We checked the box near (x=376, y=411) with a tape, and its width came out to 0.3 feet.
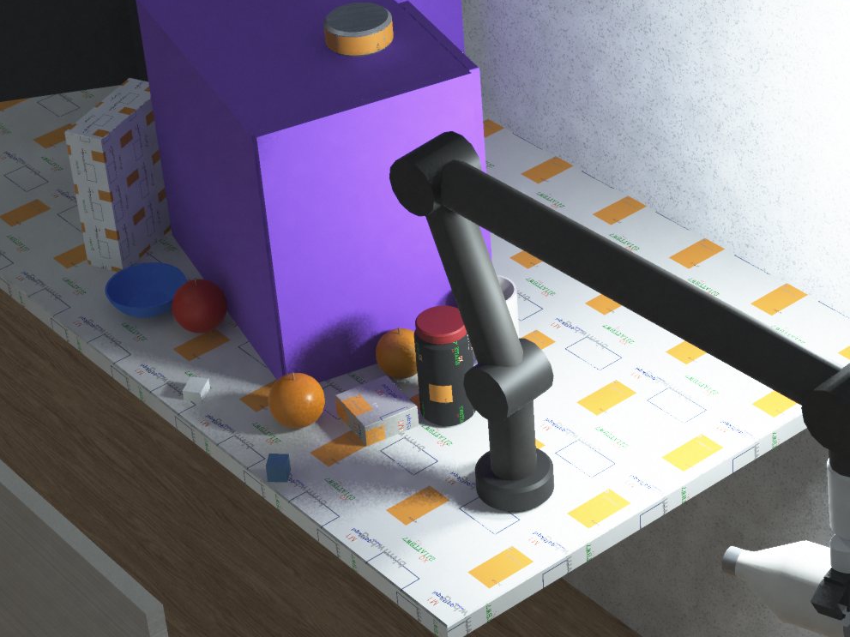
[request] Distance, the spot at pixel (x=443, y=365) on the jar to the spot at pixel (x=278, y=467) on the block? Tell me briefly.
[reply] It comes to 0.9 feet.
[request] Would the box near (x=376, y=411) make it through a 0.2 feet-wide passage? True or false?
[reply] False.
